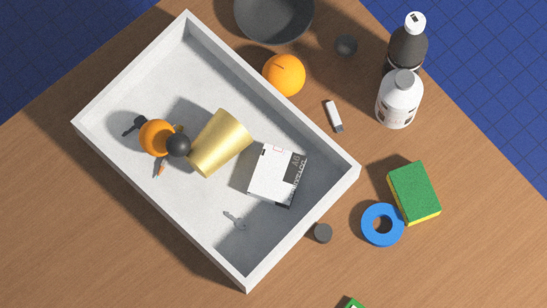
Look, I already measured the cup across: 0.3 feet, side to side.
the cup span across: 0.3 feet
